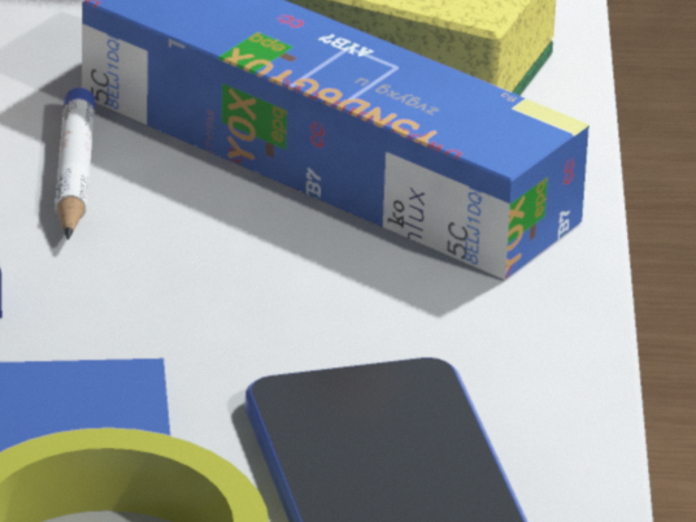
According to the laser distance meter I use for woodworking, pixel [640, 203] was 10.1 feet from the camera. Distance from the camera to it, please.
The depth is 10.1 feet.
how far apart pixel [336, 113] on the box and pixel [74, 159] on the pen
0.3 feet
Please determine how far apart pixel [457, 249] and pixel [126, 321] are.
Straight line: 0.4 feet.
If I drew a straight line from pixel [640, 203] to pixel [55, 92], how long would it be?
I get 4.9 feet.
